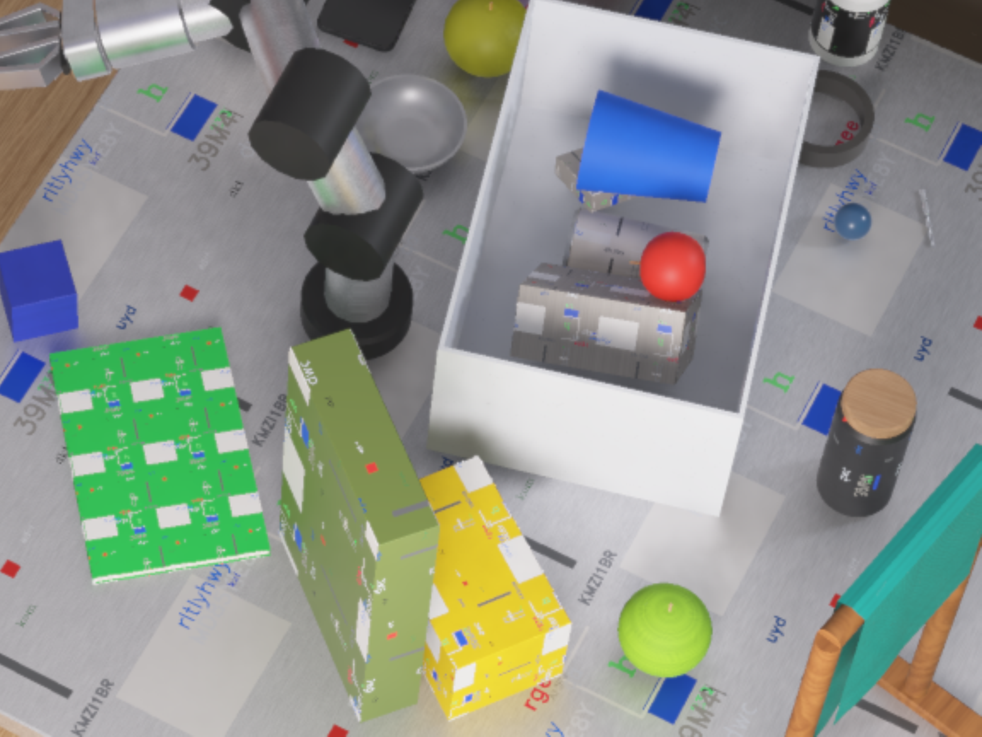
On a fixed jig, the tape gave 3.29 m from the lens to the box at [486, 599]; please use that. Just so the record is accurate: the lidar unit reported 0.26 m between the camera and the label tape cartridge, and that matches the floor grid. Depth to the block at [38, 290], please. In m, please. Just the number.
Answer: 3.5
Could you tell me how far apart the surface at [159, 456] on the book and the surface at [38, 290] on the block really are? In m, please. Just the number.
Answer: 0.18
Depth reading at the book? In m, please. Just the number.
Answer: 3.46
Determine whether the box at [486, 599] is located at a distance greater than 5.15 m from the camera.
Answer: No.
